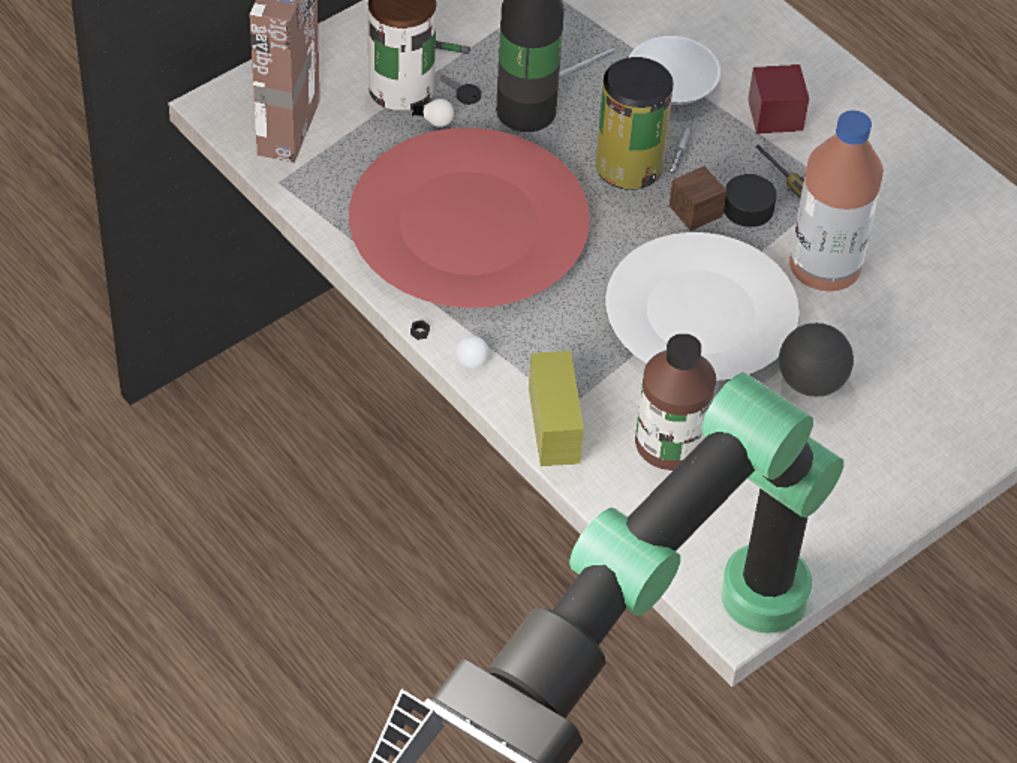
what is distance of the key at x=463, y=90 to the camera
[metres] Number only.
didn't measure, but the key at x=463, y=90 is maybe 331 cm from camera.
2.53
